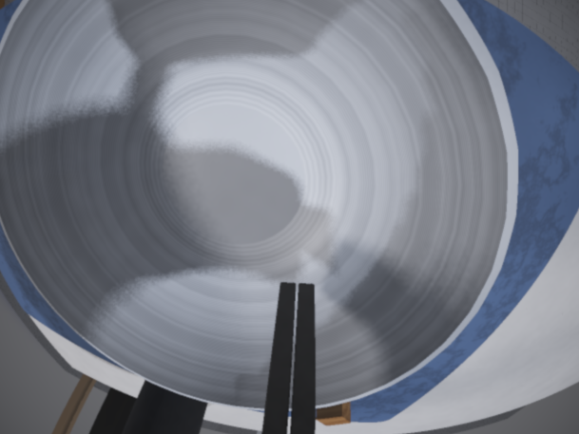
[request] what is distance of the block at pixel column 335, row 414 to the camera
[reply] It's 21.2 cm away.
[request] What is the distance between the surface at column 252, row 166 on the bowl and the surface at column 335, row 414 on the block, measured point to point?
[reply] They're about 24.6 cm apart.
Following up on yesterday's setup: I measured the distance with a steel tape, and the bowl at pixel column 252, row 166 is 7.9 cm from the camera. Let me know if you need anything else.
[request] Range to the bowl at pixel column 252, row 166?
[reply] It's 7.9 cm, as stated.
